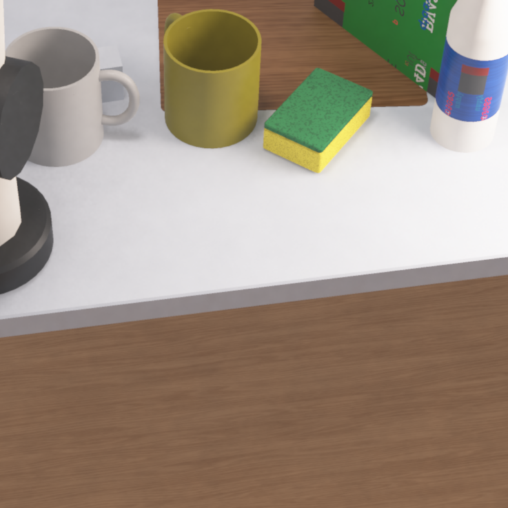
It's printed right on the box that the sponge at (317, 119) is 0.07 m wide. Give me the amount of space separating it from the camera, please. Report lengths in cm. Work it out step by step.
Physical size = 7.0 cm (your figure)
Endpoints: (290, 95), (345, 143)
Apparent size = √((345 − 290)² + (143 − 95)²) = 73 px
Focal length ≈ 1440 px
Distance from the camera = focal length × physical size / apparent size = 1440 × 7.0 / 73 = 138.1 cm
